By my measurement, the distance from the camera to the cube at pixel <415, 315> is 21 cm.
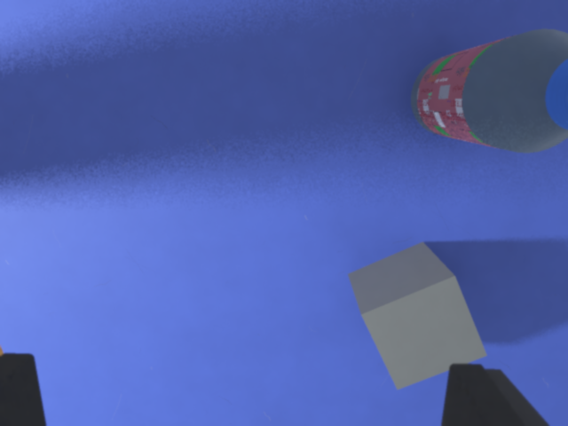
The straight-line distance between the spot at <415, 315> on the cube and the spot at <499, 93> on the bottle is 12 cm.
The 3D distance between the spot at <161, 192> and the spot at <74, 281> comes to 9 cm.
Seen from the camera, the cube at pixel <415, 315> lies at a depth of 21 cm.
